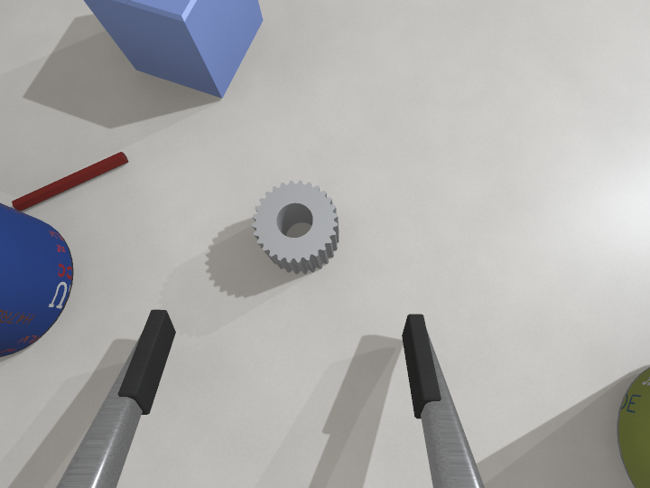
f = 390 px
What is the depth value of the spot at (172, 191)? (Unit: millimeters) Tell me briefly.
Maybe 157 mm.
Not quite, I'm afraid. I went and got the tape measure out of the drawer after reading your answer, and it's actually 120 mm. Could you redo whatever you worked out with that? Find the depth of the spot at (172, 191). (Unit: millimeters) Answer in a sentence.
You said it's 120 mm.
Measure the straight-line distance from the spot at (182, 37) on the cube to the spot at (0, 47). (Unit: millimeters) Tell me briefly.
Straight line: 85 mm.
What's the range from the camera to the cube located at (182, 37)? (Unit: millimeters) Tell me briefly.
103 mm.
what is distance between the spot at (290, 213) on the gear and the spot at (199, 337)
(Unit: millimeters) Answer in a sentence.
I get 42 mm.
